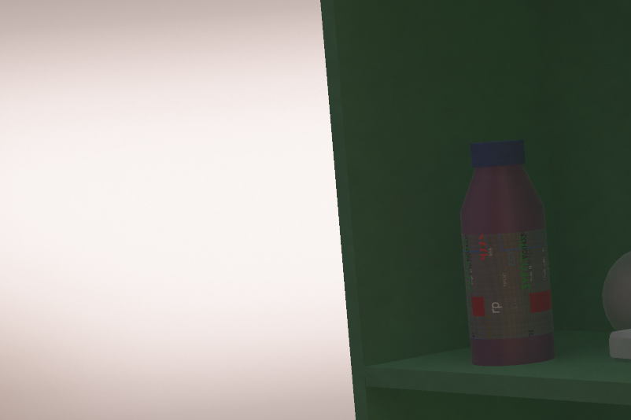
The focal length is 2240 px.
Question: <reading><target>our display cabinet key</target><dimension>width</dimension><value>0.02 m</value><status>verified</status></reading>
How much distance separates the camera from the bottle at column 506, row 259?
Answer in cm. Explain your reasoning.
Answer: Physical span ≈ 4.6 cm
Edges: (464, 256), (547, 249)
Span in pixels = √((547 - 464)² + (256 - 249)²) = 83 px
Depth = focal length · physical span / span in pixels = 2240 · 4.6 / 83 = 124.1 cm
